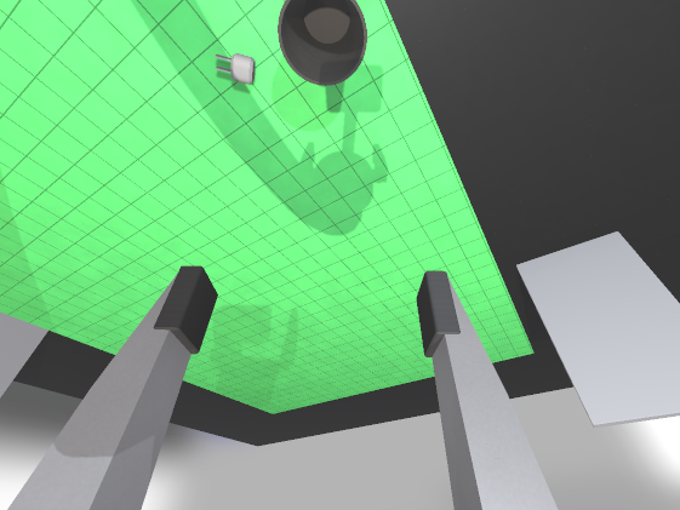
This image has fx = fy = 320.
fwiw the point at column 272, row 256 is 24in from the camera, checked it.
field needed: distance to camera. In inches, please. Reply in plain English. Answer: The answer is 24in.
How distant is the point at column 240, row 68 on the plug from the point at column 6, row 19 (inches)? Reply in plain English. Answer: It comes to 9.5in.
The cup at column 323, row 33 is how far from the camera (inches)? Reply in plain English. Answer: It's 13.4in away.
